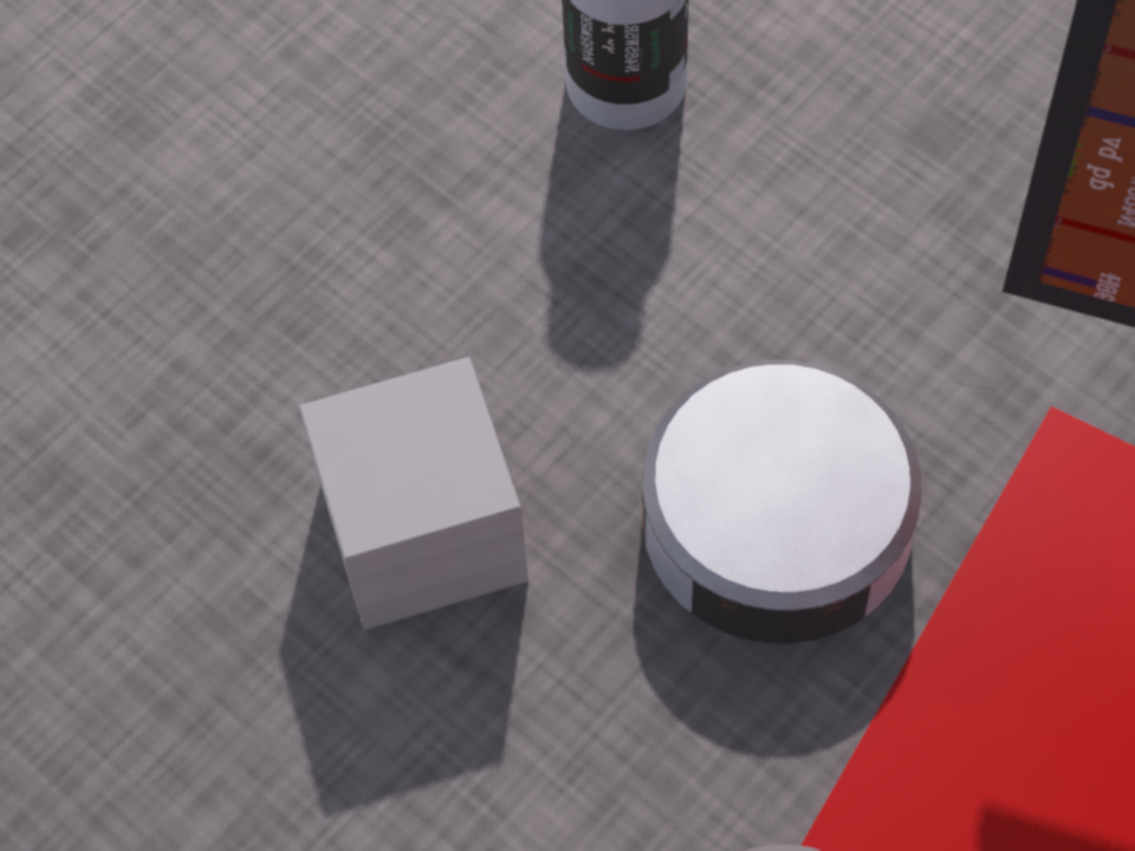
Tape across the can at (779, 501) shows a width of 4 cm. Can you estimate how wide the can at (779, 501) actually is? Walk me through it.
Actual size ≈ 4.0 cm, as given
So the width is 4.0 cm.
